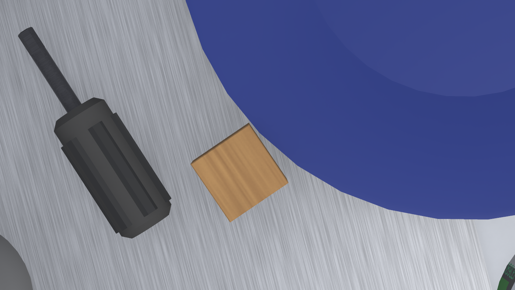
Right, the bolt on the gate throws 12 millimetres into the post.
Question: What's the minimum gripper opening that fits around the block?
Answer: 28 millimetres

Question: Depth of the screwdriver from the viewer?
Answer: 552 millimetres

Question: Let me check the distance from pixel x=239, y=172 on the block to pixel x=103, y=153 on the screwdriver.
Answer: 55 millimetres

